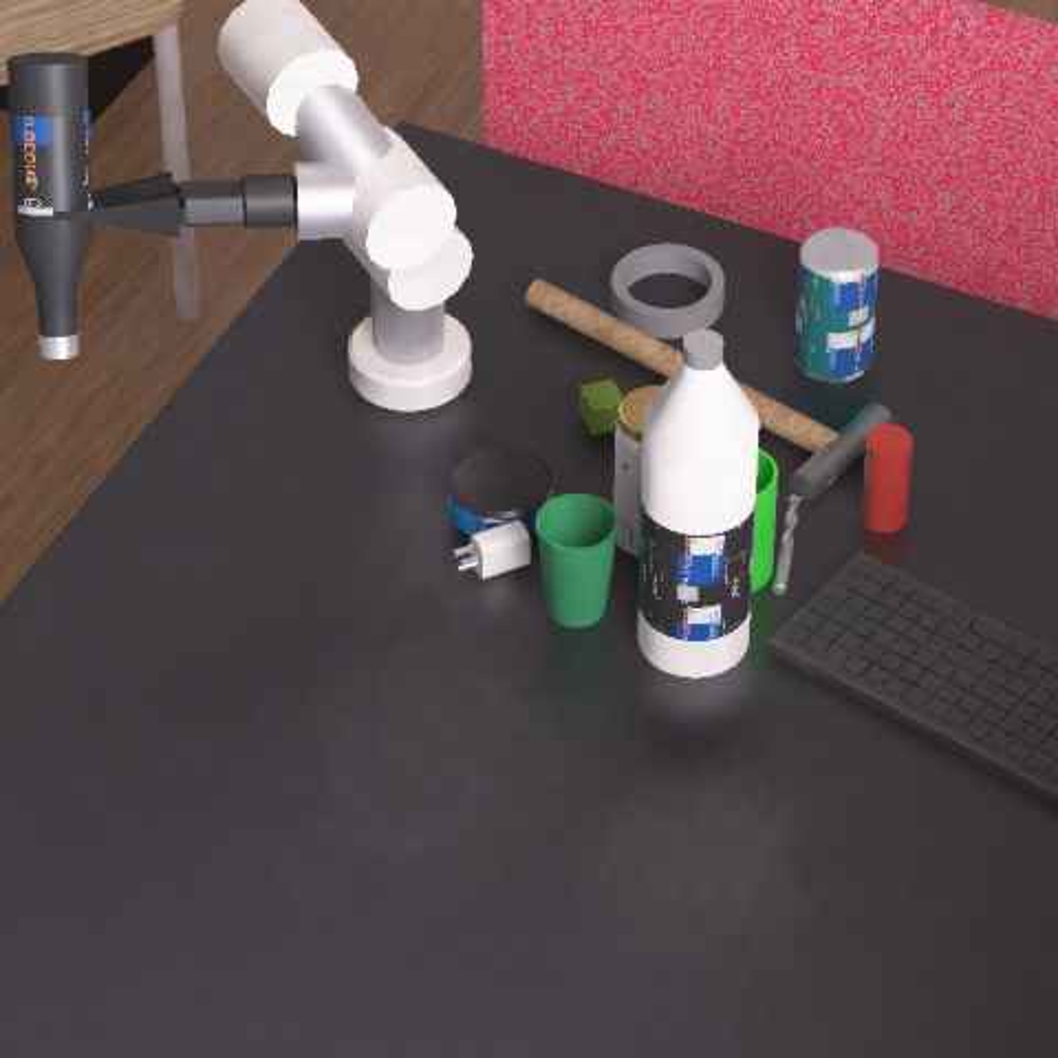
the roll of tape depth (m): 3.5
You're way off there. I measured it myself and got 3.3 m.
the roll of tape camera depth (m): 3.3
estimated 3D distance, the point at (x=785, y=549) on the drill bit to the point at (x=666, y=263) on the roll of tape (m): 0.3
